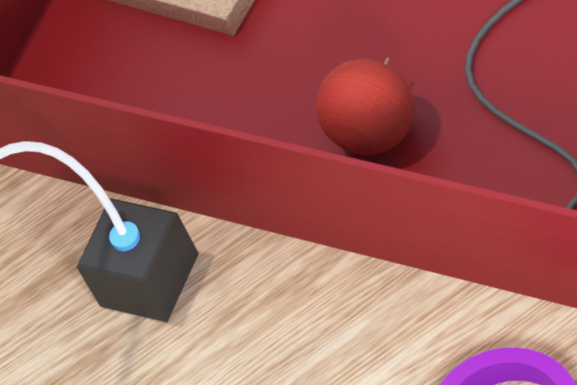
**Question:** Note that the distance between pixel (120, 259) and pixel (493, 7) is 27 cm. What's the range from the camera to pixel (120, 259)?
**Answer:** The z-distance from the camera to pixel (120, 259) is 160 cm.

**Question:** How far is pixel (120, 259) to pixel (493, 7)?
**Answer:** The vector from pixel (120, 259) to pixel (493, 7) has a length of 27 cm.

